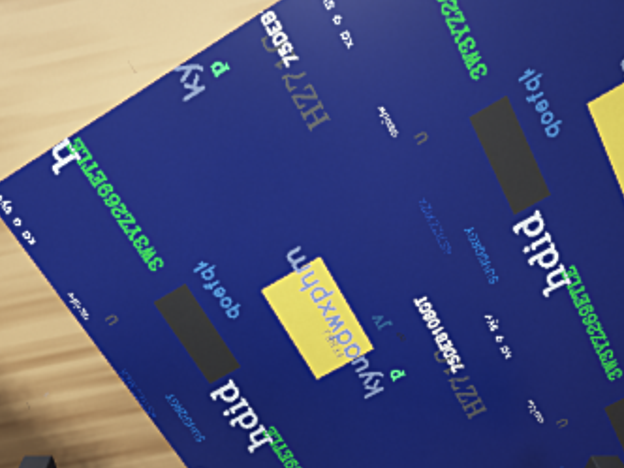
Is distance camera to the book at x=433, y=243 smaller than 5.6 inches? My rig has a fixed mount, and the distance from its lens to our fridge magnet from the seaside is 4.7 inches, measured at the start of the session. yes
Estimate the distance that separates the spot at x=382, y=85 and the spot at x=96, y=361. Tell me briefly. About 4.2 inches.
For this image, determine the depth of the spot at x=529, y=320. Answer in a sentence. It's roughly 5 inches from the lens.
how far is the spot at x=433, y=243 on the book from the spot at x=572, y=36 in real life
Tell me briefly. 1.9 inches or so.
